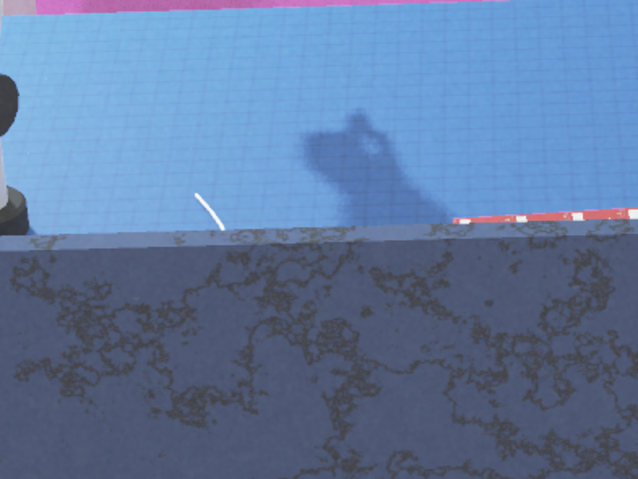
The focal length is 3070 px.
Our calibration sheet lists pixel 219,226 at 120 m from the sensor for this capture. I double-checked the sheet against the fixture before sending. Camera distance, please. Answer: That 120 m doesn't fit this picture. I'd estimate 3 m.
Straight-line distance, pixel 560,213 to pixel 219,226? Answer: roughly 0.35 m
